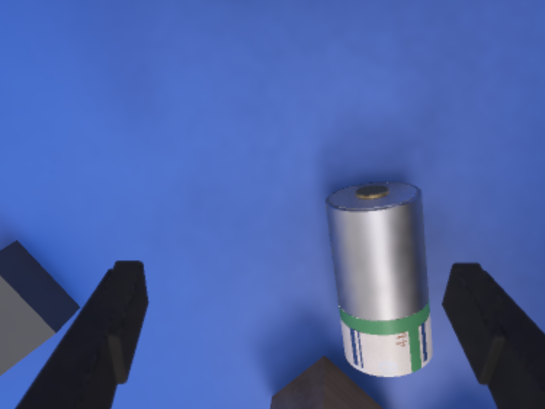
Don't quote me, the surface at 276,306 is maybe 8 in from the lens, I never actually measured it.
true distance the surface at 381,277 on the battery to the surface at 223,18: 3.3 in
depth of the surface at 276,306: 6.5 in
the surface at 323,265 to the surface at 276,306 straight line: 0.9 in
